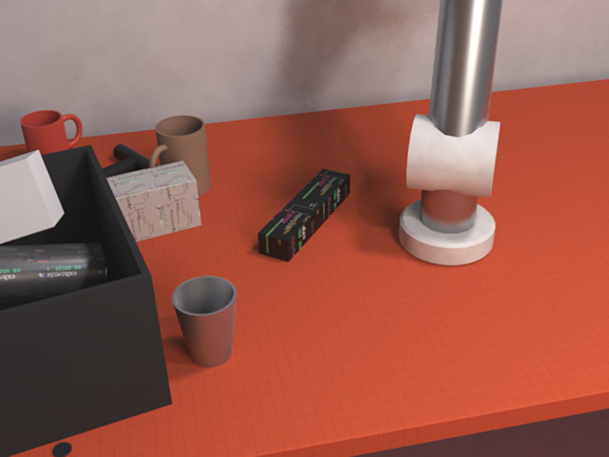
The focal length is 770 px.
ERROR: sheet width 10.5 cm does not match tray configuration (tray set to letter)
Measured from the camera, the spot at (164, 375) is 79.8 cm away.
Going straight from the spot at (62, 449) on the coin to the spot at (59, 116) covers 64.3 cm.
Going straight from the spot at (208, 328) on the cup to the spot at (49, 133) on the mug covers 55.4 cm.
